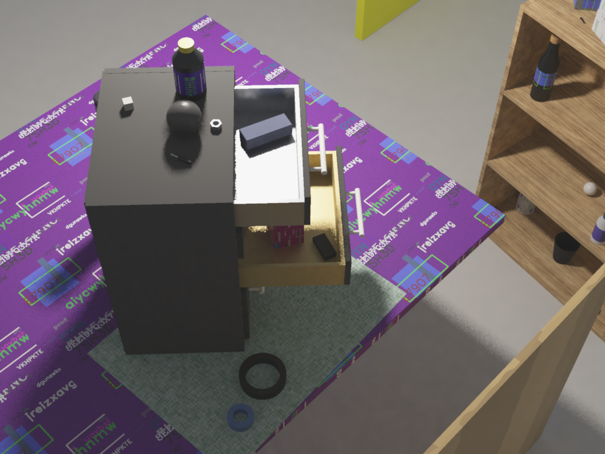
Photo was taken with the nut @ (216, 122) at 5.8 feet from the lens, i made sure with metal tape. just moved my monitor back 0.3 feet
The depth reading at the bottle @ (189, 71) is 5.7 feet.
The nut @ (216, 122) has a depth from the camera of 5.8 feet.
